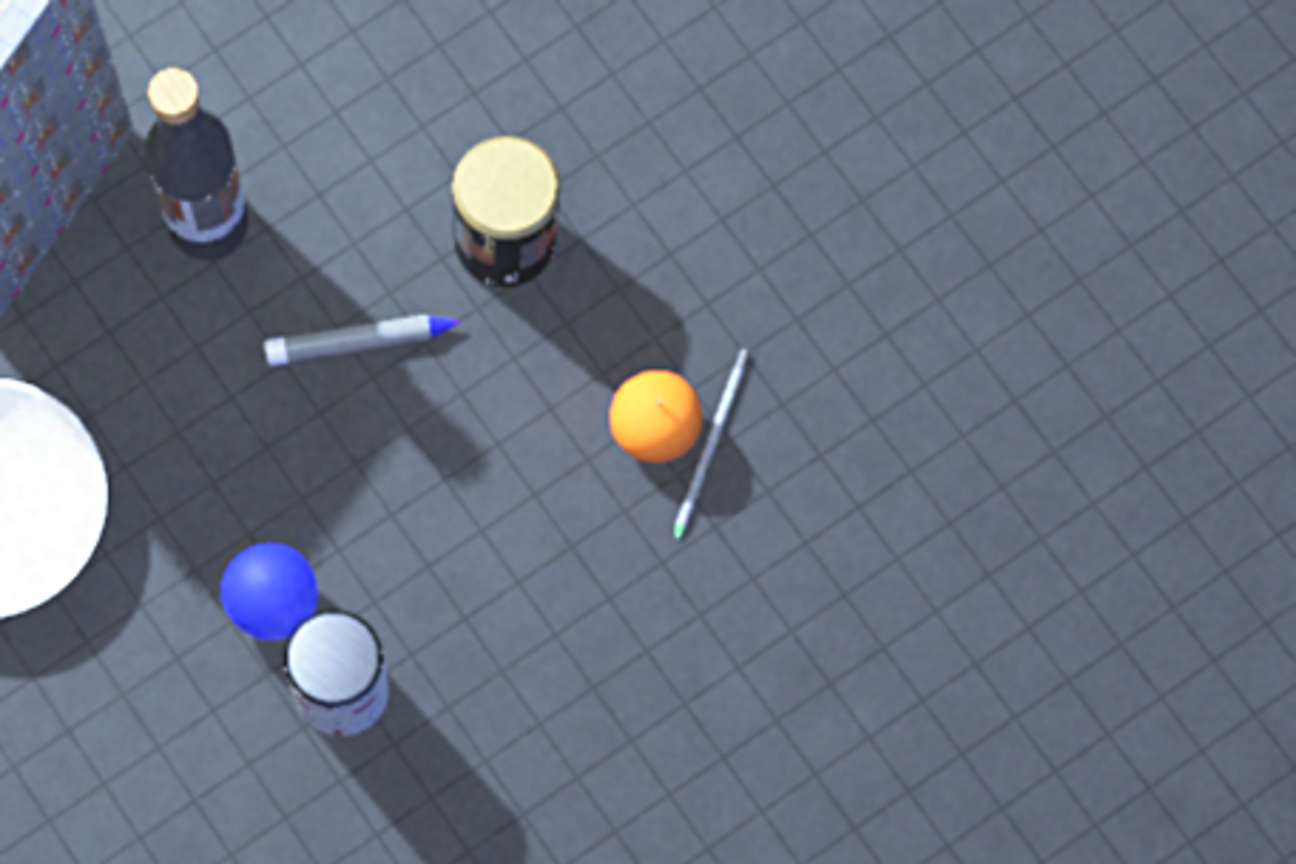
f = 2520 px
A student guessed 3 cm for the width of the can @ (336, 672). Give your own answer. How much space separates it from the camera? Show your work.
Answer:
Physical span ≈ 6.2 cm
Edge pixels: (294, 687), (383, 657)
Span in the image = √((383 − 294)² + (687 − 657)²) = 94 px
Depth = focal length × physical span / span in the image = 2520 × 6.2 / 94 = 166.2 cm
